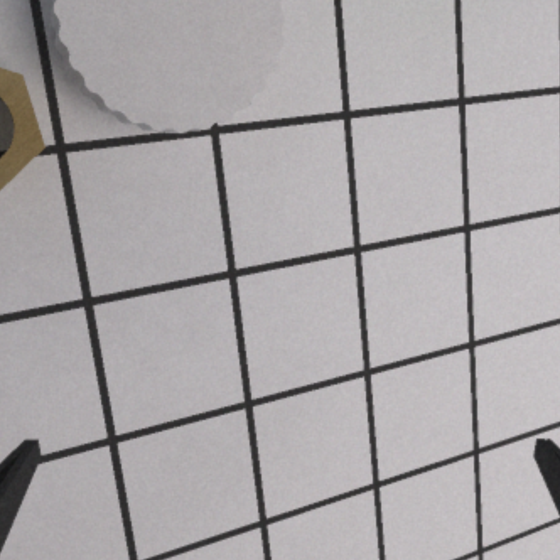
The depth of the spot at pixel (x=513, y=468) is 22.3 centimetres.
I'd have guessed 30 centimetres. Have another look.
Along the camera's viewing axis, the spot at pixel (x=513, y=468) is 22.3 centimetres out.
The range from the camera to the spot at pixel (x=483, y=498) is 22.1 centimetres.
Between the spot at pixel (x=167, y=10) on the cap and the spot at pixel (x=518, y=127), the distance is 11.1 centimetres.
